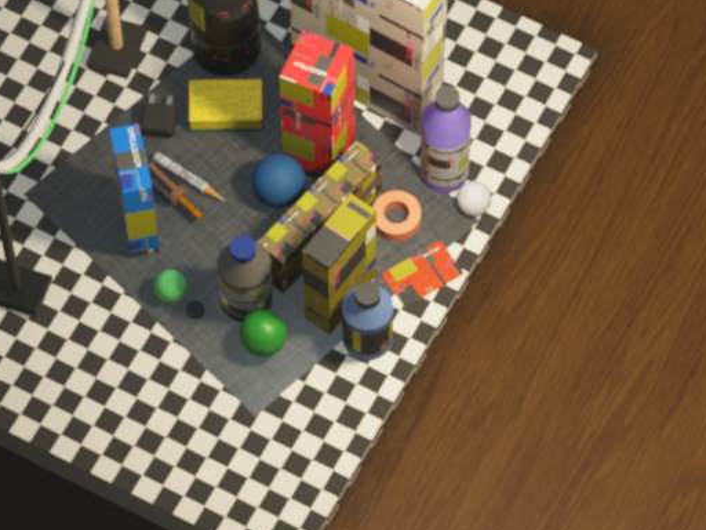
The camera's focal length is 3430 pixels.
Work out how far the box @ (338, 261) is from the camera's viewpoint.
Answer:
4 meters
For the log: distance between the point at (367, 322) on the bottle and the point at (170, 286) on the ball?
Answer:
0.26 meters
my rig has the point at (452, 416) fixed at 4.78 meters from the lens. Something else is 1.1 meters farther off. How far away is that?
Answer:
5.88 meters
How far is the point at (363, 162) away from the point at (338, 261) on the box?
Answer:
0.19 meters
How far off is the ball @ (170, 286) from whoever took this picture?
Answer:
4.13 meters
